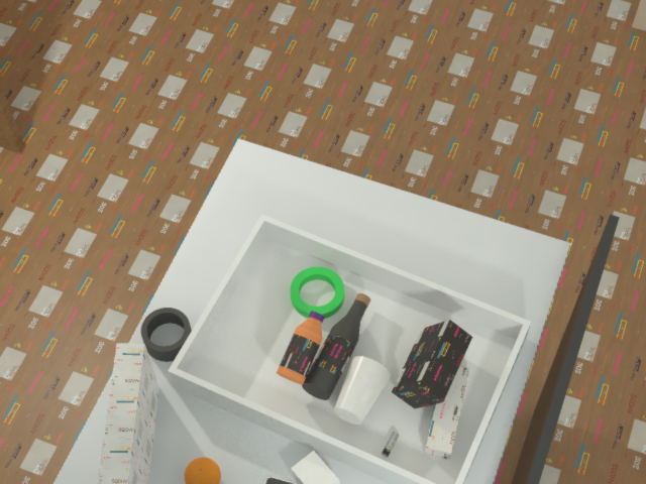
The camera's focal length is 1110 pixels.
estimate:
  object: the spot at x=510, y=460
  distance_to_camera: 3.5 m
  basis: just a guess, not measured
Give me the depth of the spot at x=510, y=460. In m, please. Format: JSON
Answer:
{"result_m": 3.06}
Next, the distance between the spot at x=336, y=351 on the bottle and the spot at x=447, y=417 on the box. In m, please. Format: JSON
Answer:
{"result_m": 0.25}
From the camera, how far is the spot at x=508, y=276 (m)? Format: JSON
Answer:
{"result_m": 2.34}
